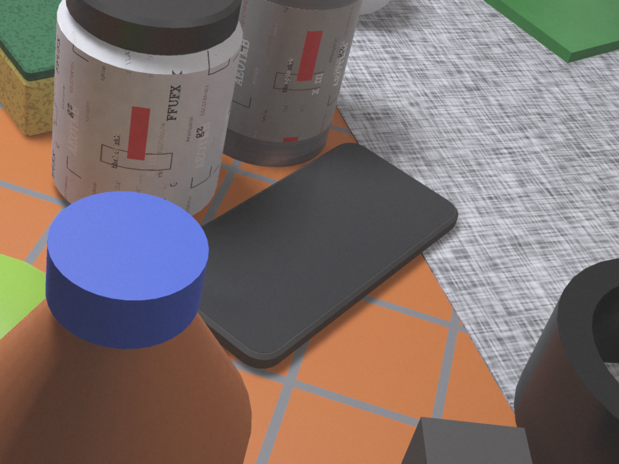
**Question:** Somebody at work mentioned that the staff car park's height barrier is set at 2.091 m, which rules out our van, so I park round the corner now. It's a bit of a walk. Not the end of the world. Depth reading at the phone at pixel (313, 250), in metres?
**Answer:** 0.431

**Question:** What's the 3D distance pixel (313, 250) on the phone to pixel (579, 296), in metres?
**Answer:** 0.112

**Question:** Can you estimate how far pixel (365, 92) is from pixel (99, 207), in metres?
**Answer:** 0.362

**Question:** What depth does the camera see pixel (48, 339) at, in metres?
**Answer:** 0.198

